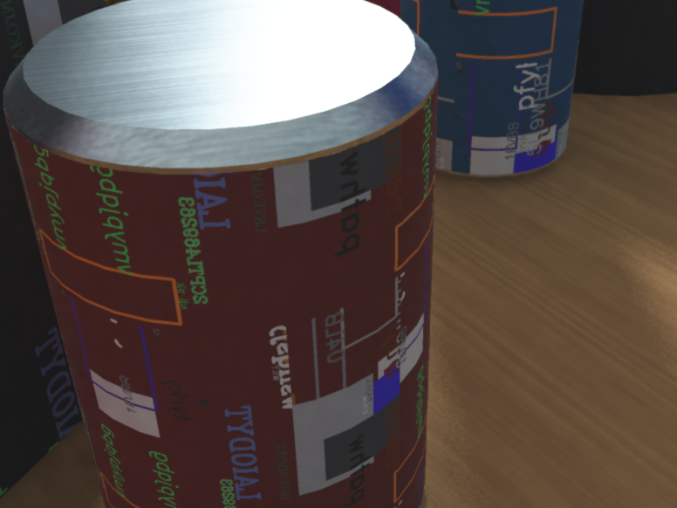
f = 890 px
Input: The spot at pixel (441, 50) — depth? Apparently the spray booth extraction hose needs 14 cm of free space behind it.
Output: 30.6 cm.
